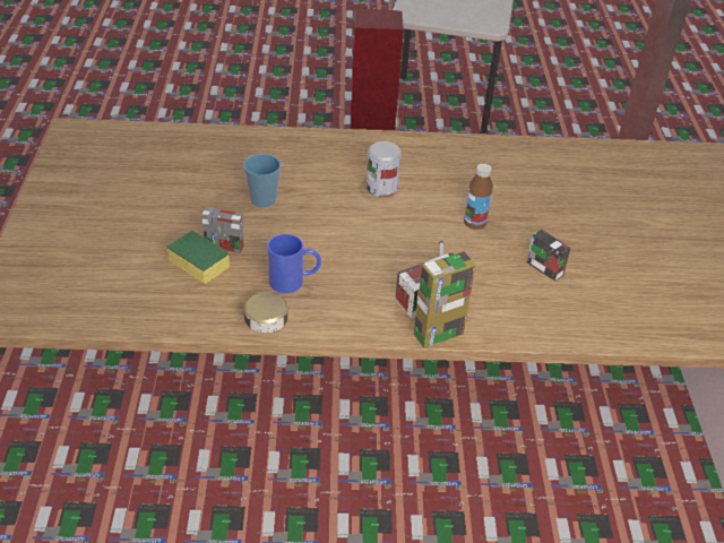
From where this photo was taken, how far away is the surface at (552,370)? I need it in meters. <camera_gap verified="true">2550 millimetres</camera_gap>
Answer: 2.55 m
